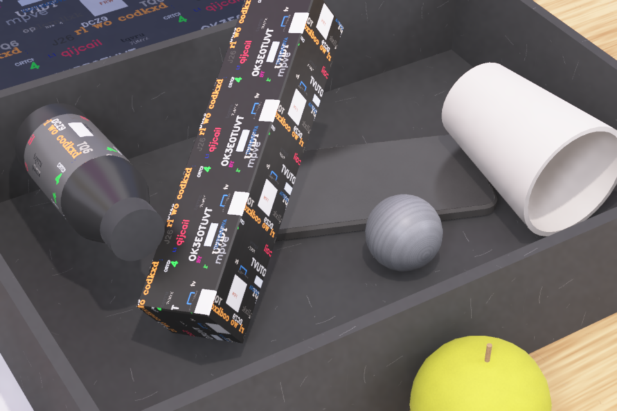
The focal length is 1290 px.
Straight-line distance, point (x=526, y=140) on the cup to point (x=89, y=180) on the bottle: 24 cm.
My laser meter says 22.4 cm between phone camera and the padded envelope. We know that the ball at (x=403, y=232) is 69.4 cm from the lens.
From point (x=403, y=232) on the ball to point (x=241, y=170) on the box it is 9.6 cm.
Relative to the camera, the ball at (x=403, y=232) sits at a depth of 69.4 cm.
